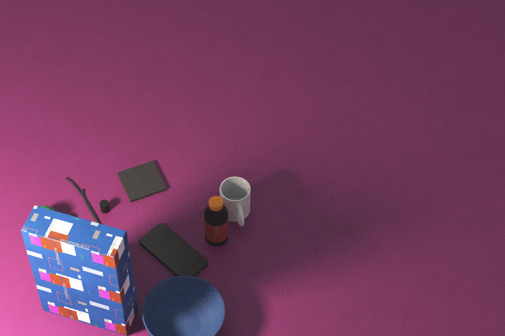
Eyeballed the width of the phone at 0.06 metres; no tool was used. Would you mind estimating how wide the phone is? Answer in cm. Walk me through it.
Depth ≈ 220.1 cm
Edges: (163, 265), (184, 240)
Size in pixels = √((184 − 163)² + (265 − 240)²) = 33 px
Focal length ≈ 1040 px
True size = depth × size in pixels ÷ focal length = 220.1 × 33 ÷ 1040 = 7.0 cm
